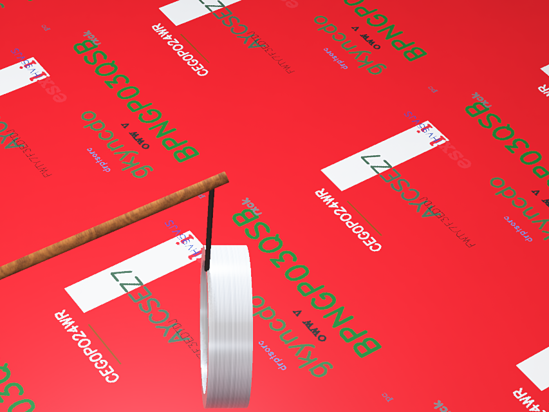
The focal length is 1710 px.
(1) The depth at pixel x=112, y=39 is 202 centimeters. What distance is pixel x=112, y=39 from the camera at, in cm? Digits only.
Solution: 202
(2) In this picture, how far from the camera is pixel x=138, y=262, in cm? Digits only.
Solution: 177.6
